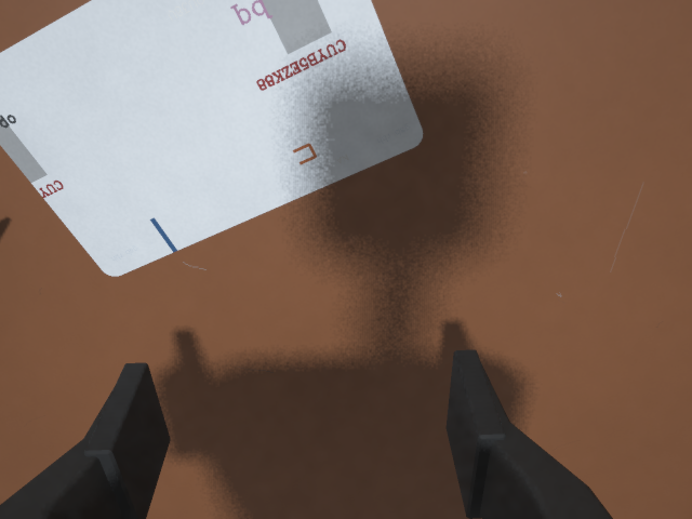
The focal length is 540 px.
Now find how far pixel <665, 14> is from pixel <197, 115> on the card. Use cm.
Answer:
9.7 centimeters
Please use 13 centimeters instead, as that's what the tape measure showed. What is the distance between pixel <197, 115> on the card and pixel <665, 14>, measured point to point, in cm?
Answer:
13 centimeters
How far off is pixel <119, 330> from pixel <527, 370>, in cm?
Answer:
15.2 centimeters
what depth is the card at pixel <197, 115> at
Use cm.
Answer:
15.5 centimeters
